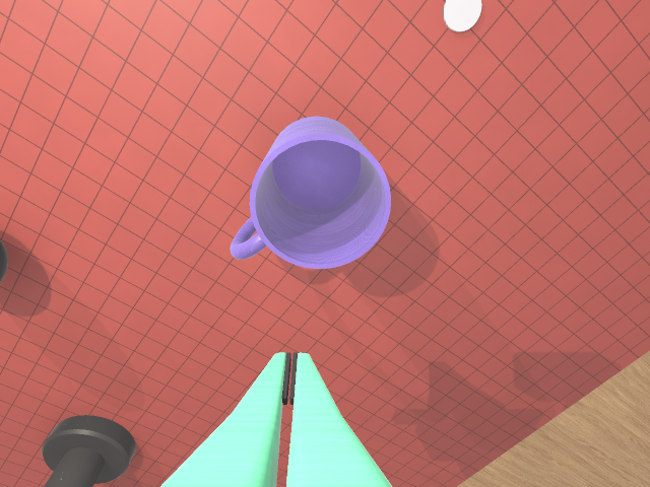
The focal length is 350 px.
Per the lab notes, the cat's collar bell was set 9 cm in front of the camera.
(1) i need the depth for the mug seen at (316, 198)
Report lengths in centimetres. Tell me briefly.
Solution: 28.4 cm, roughly.
